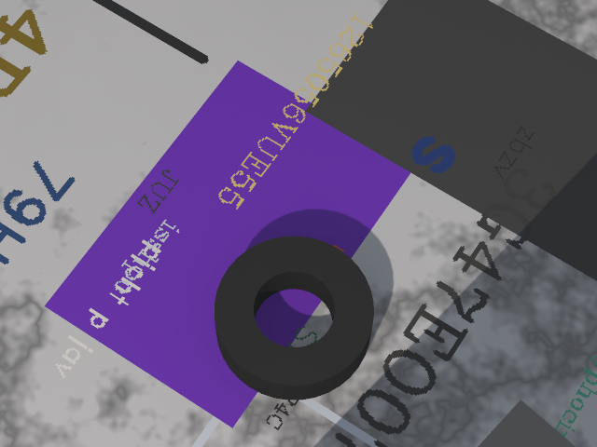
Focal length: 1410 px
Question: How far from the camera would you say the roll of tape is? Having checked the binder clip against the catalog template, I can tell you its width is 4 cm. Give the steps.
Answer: Real size ≈ 6.2 cm
Opposite edges: (215, 318), (372, 318)
Apparent size = 372 - 215 = 157 px
Depth = focal length * real size / apparent size = 1410 * 6.2 / 157 = 55.7 cm
